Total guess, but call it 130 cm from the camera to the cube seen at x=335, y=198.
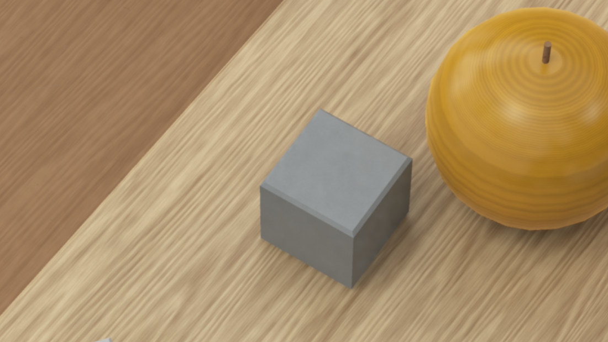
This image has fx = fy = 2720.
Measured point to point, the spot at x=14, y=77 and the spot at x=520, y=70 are 99.6 cm apart.
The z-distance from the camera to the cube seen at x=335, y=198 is 94.4 cm.
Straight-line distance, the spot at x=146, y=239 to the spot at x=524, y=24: 15.7 cm.
